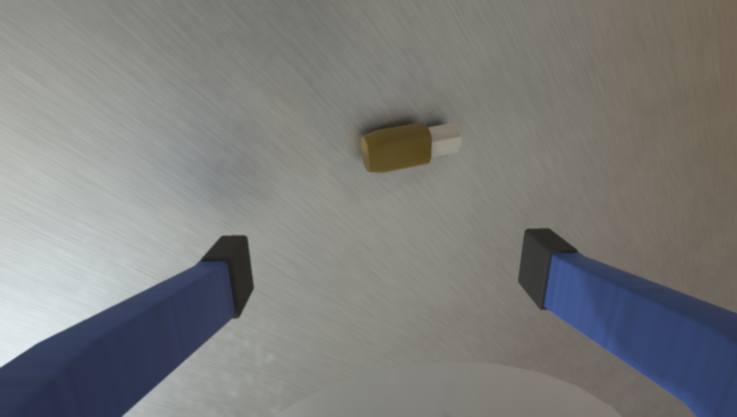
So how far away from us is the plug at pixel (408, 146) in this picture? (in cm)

15.6 cm

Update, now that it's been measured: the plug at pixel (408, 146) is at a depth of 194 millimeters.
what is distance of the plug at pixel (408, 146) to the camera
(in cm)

19.4 cm

